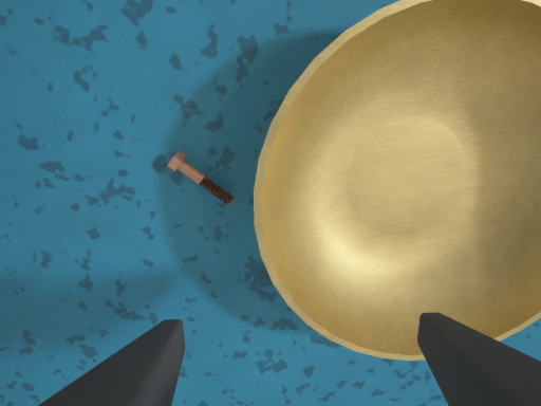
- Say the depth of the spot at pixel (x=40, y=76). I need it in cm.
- Close to 16.1 cm.
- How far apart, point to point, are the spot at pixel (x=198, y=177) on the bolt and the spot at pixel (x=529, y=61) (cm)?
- About 15 cm.
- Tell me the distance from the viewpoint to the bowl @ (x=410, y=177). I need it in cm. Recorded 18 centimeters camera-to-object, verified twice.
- Depth: 18 cm.
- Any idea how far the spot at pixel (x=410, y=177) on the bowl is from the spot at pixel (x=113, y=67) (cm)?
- It comes to 14.9 cm.
